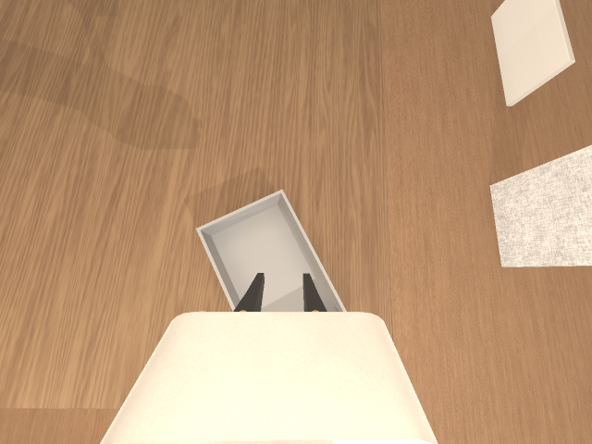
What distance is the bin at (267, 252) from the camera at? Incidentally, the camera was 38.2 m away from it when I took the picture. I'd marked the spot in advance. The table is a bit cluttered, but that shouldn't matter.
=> I think there's been a mix-up: it looks like 38.2 centimetres, not 38.2 m.
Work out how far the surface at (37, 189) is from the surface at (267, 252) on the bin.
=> 39.5 centimetres.
